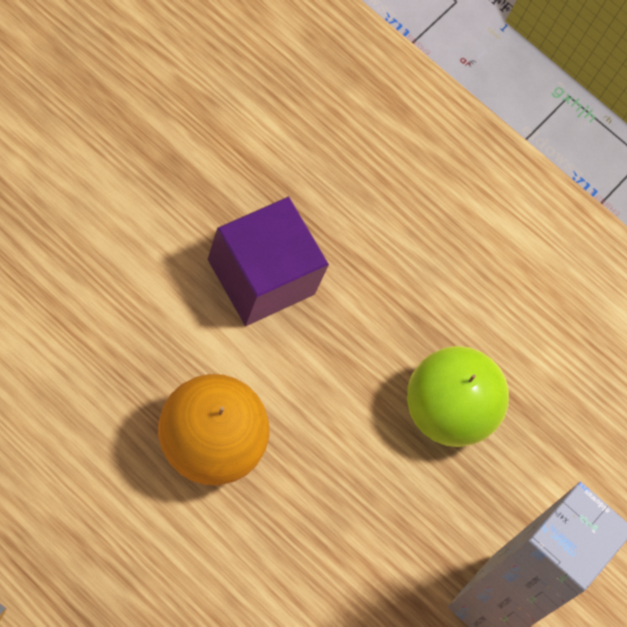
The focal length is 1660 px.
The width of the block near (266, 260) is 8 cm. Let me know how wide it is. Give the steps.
Real span = 8.0 cm (your figure)
No estimate is needed, so the answer is 8.0 cm.
